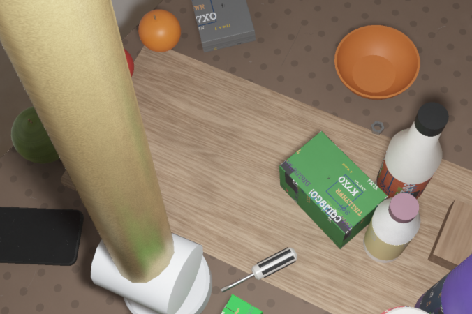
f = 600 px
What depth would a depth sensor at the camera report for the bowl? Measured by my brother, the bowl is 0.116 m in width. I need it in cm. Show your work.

Real span ≈ 11.6 cm (from the question)
Edges: (334, 62), (419, 62)
Span in the image = 419 - 334 = 85 px
Distance = focal length * real span / span in the image = 600 * 11.6 / 85 = 81.9 cm
